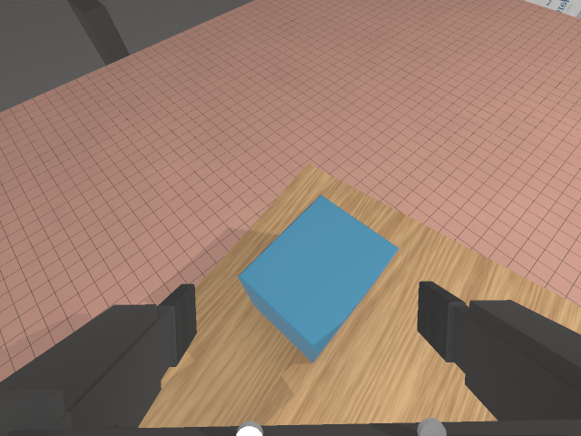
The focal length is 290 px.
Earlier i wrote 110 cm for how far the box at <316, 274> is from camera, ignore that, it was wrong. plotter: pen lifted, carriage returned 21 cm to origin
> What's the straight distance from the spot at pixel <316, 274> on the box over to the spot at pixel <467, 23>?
approx 43.6 cm
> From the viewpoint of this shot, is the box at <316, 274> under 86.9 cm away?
Yes.
